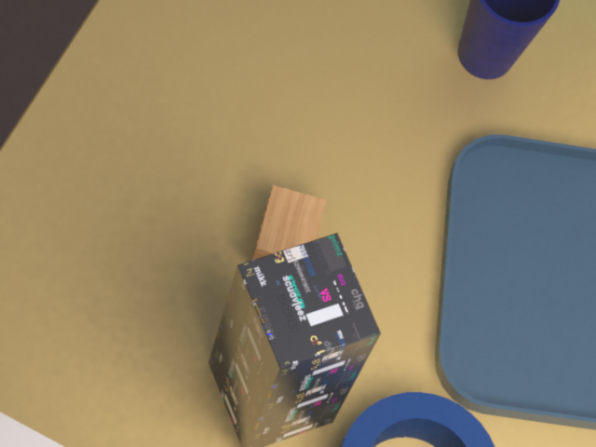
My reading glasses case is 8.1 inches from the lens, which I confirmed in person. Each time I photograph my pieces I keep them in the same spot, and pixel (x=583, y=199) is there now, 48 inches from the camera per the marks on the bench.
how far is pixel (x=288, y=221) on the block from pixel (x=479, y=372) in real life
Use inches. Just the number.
6.1

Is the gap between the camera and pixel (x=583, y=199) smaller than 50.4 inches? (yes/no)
Yes

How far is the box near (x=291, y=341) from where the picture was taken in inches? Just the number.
38.4

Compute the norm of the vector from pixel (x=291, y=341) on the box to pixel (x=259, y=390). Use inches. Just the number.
2.6

